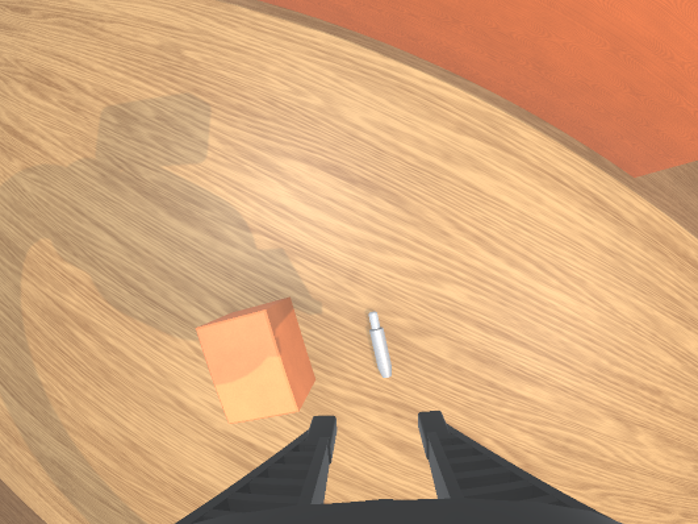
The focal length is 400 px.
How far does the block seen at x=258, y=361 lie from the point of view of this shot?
0.201 meters

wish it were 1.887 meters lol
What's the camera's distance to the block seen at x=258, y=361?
0.201 meters

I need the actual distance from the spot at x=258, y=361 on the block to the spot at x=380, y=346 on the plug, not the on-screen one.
0.079 meters

